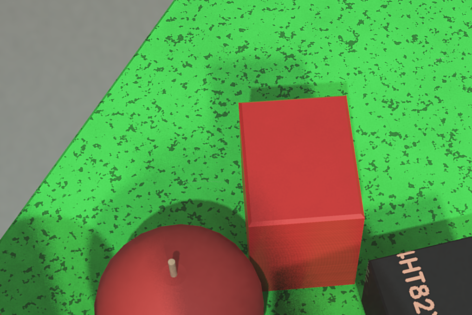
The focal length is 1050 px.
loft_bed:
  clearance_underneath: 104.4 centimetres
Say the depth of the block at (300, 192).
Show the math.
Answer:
Actual size ≈ 4.5 cm
Endpoints: (244, 197), (360, 188)
Size in the image = sqrt((360 - 244)^2 + (197 - 188)^2) = 116 px
Depth = focal length * actual size / size in the image = 1050 * 4.5 / 116 = 40.7 cm
